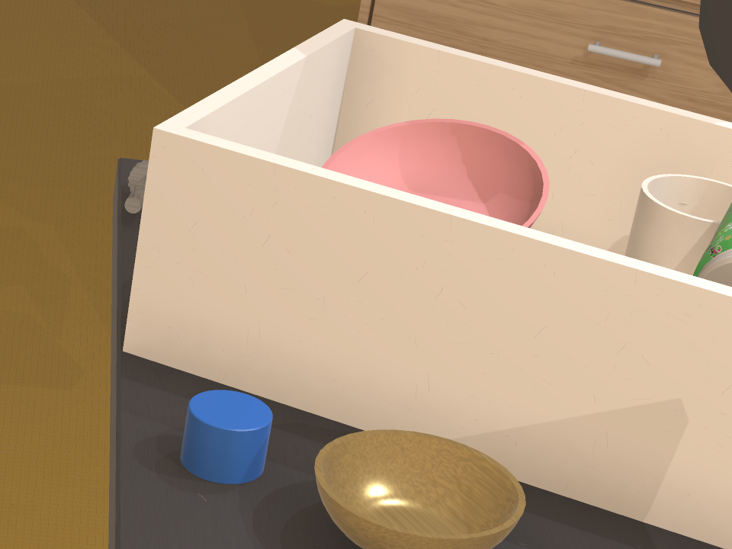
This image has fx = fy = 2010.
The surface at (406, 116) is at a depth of 118 cm.
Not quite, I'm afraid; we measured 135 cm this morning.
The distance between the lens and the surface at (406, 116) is 135 cm.
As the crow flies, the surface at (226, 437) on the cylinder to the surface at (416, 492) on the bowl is 10 cm.
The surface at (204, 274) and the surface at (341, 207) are 9 cm apart.
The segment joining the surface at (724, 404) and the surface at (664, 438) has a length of 4 cm.
